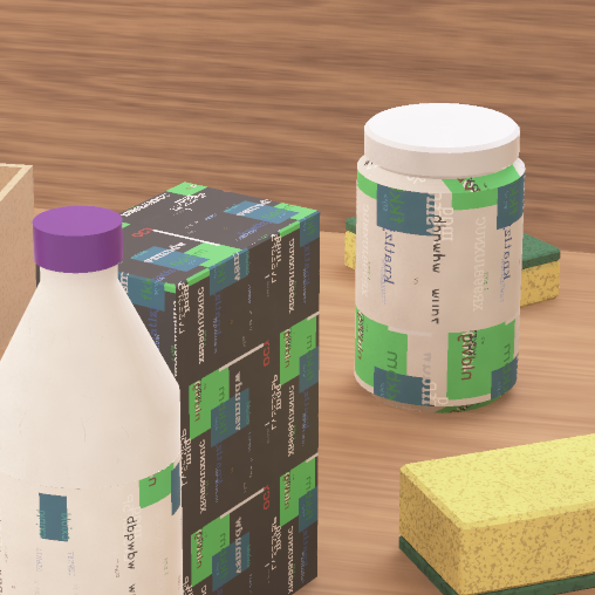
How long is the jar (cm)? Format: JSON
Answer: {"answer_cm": 14.4}
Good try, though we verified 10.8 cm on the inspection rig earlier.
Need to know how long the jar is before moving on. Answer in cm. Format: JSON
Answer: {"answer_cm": 10.8}
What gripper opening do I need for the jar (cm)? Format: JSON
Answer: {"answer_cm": 5.7}
